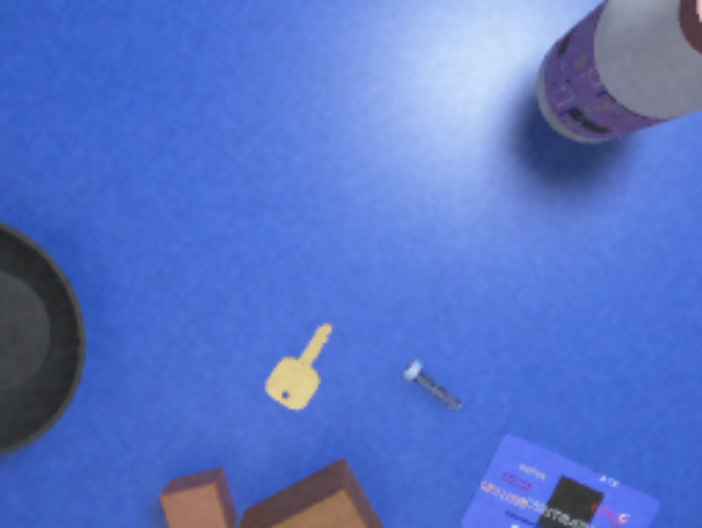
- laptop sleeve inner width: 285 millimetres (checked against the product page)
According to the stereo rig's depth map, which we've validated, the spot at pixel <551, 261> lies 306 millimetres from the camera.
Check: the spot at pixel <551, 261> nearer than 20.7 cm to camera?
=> no
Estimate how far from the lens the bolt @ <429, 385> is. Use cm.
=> The depth is 30.1 cm.
